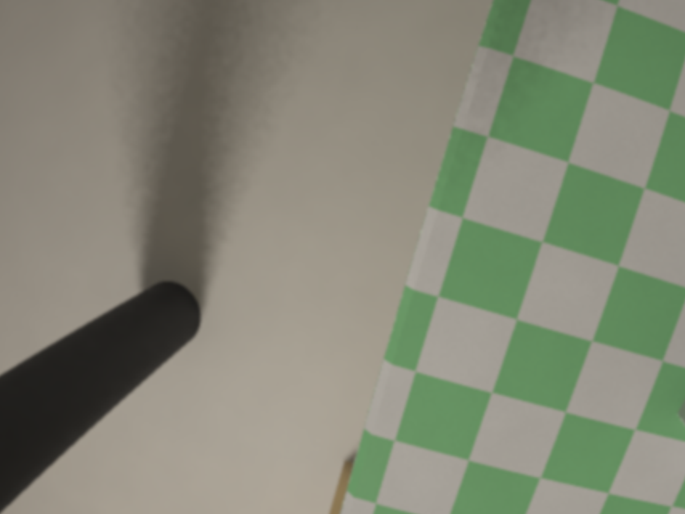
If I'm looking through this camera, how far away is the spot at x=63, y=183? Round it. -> 35 in.
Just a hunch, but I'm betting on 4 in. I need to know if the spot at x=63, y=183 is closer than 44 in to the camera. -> Yes.
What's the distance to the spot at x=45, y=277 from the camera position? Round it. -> 36 in.
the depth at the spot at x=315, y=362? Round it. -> 35 in.
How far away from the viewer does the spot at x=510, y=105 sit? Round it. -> 5 in.
